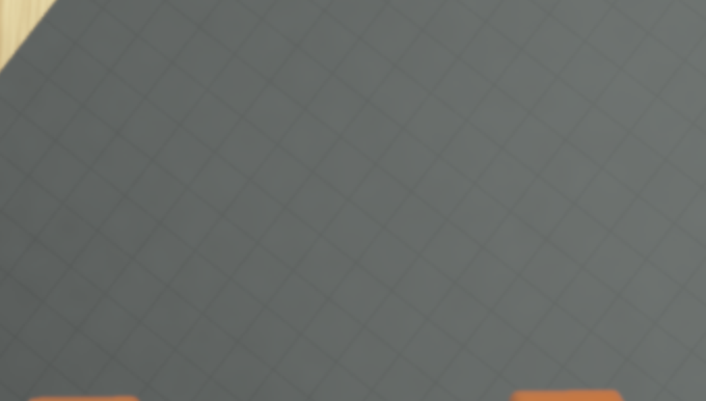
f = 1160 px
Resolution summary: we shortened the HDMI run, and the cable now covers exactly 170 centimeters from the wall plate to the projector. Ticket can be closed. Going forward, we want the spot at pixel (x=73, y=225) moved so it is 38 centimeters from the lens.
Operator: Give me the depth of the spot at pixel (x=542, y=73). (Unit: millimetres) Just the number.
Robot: 239
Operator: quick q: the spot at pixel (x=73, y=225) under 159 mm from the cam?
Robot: No
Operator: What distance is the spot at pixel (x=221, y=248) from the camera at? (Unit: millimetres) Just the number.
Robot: 242
